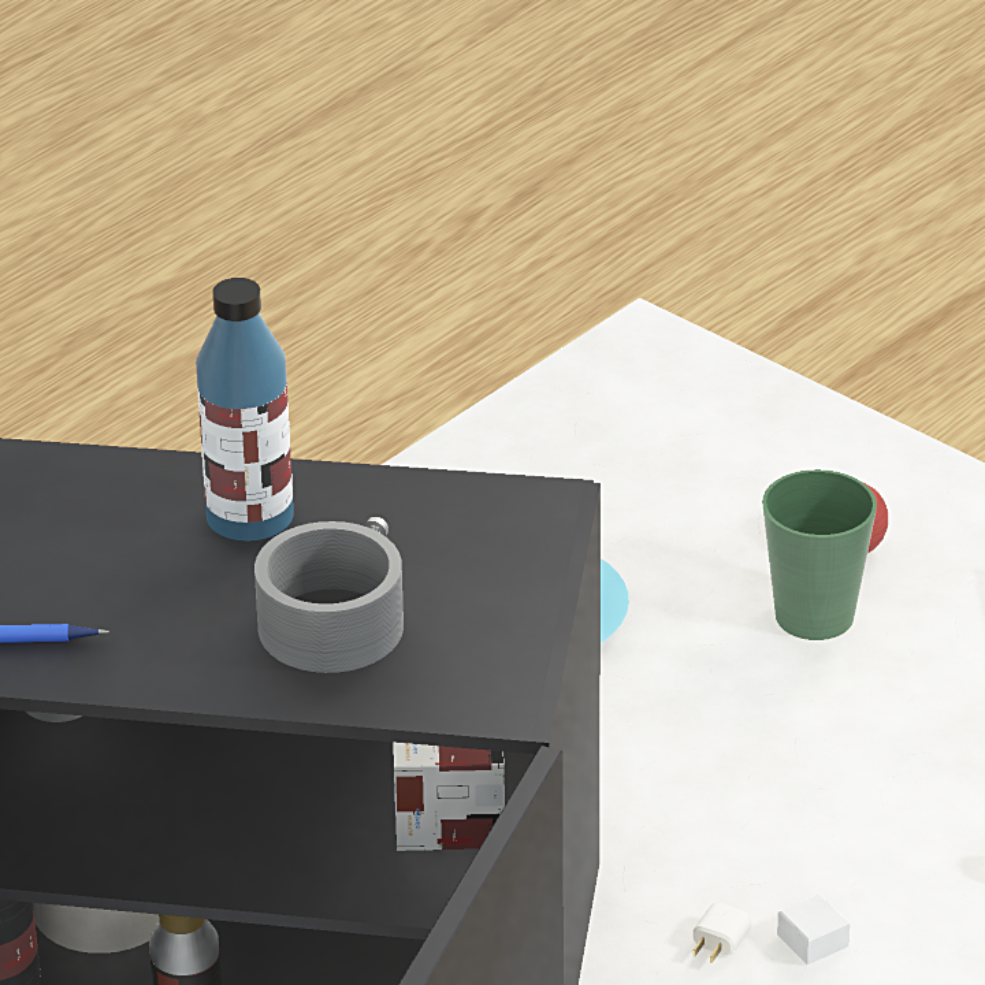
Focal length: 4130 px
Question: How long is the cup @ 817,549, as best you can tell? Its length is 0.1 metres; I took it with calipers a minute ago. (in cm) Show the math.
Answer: True span = 10.0 cm (from the question)
Answer: 10.0 cm
